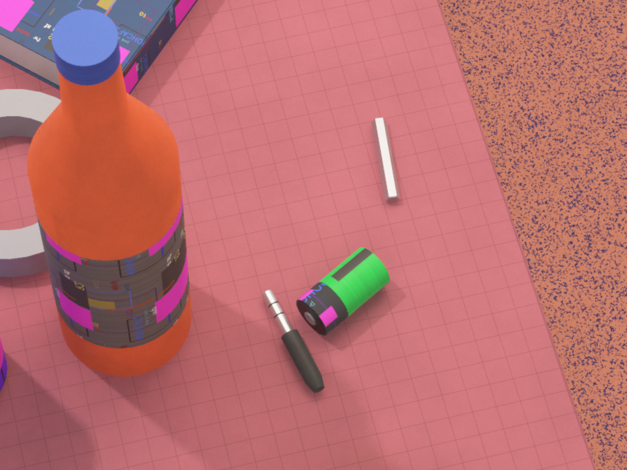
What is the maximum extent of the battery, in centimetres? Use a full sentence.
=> The overall length of the battery works out to 5.5 centimeters.
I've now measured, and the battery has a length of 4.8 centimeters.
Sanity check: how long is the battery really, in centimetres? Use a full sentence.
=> The longest visible dimension of the battery is 4.8 centimeters.
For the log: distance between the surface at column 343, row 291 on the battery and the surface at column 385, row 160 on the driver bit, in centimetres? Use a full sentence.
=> The 3D distance between the surface at column 343, row 291 on the battery and the surface at column 385, row 160 on the driver bit comes to 8.7 centimeters.
